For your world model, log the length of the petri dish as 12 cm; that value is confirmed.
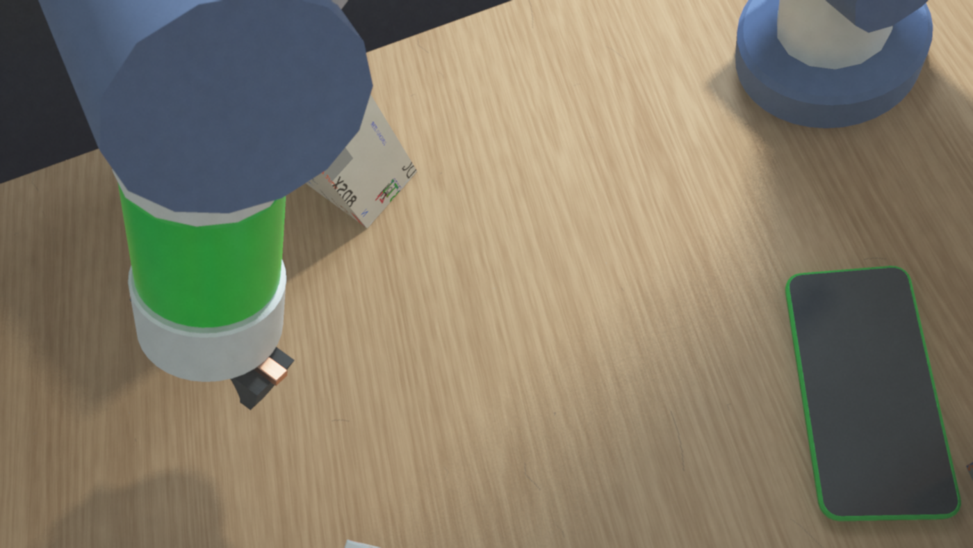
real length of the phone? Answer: 15 cm.
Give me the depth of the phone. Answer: 46.2 cm.
